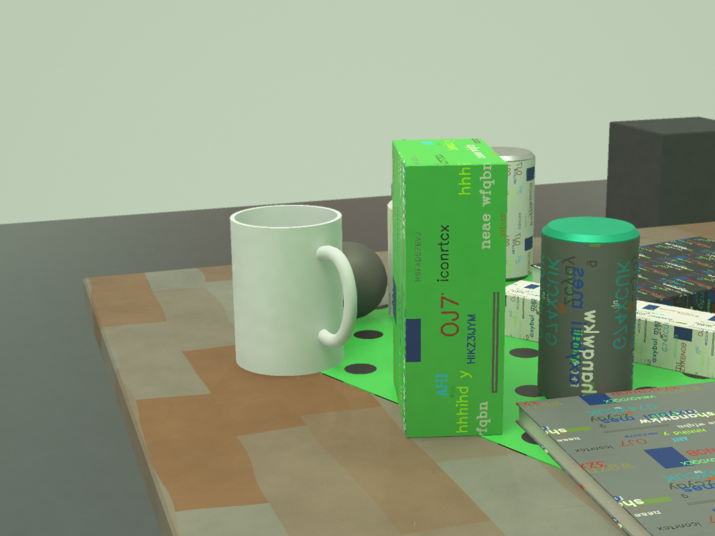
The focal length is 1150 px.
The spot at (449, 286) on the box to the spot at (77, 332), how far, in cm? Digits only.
300.6
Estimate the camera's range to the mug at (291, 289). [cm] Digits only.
84.1
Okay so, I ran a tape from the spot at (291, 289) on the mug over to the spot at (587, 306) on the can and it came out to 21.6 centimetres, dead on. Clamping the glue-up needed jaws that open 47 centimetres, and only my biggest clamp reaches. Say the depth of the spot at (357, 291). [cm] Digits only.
95.8
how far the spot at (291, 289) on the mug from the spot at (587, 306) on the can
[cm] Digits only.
21.6
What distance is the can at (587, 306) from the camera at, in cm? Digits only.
76.3
